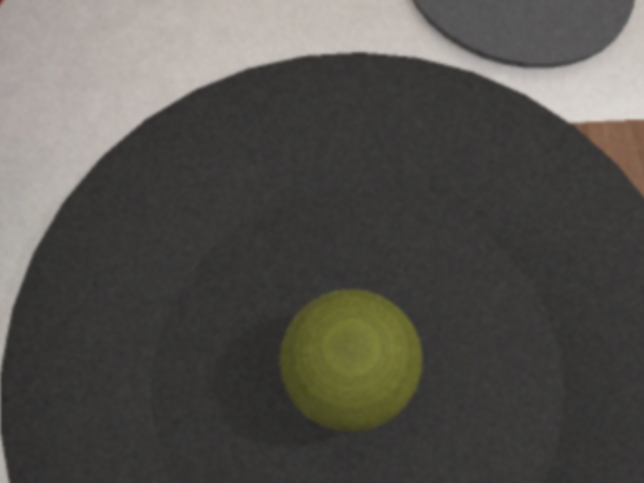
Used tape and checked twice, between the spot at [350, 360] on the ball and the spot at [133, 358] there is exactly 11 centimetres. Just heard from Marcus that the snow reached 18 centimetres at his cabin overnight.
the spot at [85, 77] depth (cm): 40
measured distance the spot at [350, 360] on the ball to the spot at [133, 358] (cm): 11
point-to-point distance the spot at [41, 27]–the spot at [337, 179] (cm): 19
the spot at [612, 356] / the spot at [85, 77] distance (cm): 30
